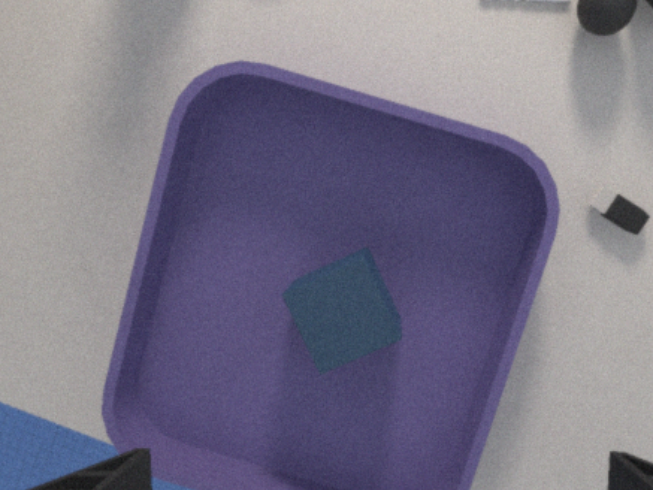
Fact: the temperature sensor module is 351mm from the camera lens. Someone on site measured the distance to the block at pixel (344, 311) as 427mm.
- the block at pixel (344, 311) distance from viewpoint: 427mm.
